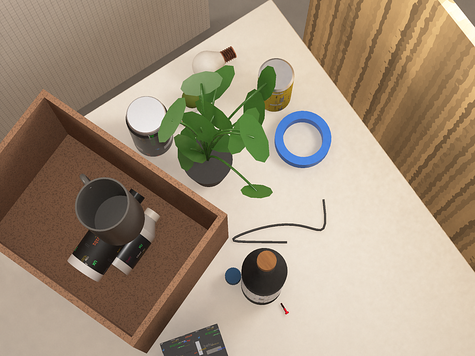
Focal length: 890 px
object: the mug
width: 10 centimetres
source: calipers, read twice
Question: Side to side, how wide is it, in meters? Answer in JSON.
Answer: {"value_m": 0.1}

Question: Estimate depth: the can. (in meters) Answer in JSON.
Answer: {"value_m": 1.27}

